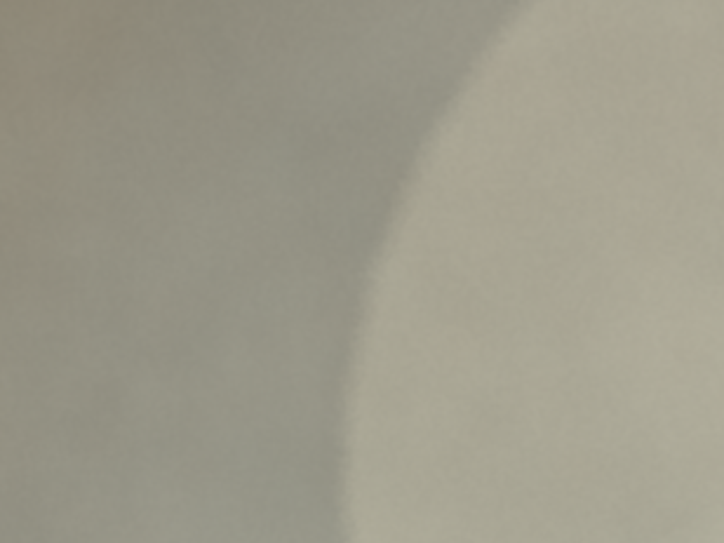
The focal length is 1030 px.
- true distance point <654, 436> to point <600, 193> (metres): 0.034
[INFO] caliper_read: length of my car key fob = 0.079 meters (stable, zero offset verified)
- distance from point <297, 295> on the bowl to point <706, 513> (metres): 0.064
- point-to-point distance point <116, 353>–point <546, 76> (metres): 0.066
